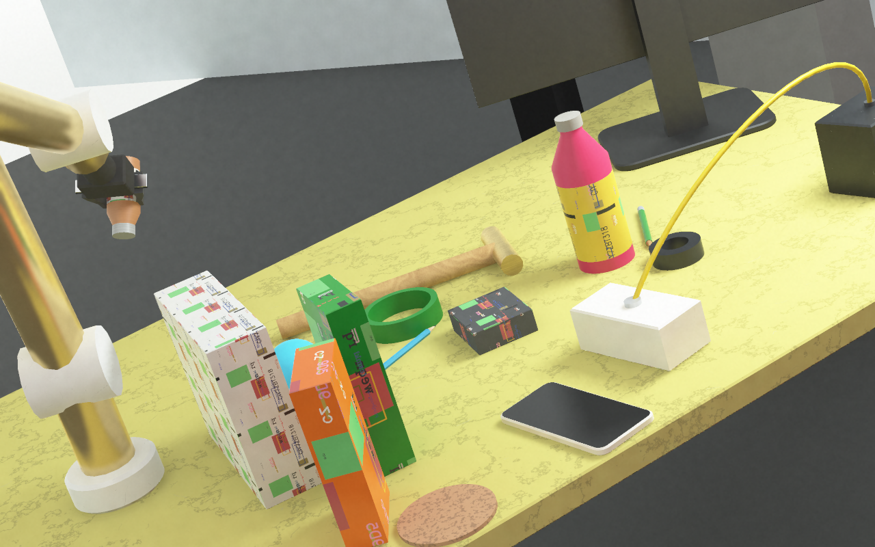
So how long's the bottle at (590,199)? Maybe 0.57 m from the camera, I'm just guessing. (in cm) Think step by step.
Depth ≈ 185.2 cm
Edge pixels: (566, 112), (609, 271)
Size in the image = √((609 − 566)² + (271 − 112)²) = 165 px
Focal length ≈ 1650 px
True size = depth × size in the image / focal length = 185.2 × 165 / 1650 = 18.5 cm
